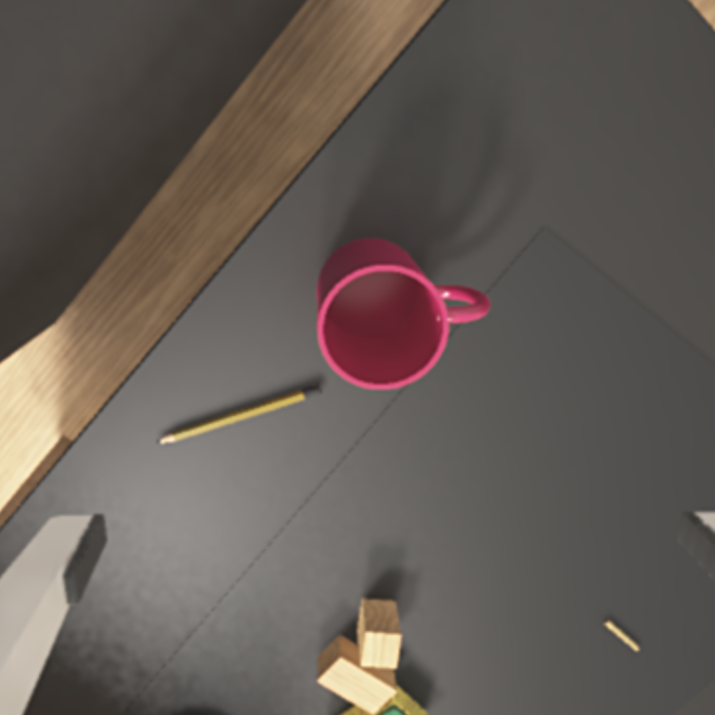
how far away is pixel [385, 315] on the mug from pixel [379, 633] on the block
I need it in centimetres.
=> 27.9 centimeters
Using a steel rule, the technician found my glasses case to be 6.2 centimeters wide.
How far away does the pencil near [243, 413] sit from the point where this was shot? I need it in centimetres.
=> 48.9 centimeters
